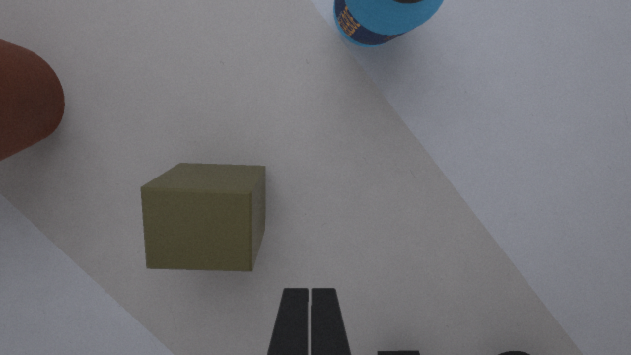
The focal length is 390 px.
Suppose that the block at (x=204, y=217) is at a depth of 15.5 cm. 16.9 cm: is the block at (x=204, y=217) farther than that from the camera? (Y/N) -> N.
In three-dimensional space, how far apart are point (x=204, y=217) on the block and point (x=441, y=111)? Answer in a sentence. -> Between point (x=204, y=217) on the block and point (x=441, y=111), the distance is 12.6 cm.
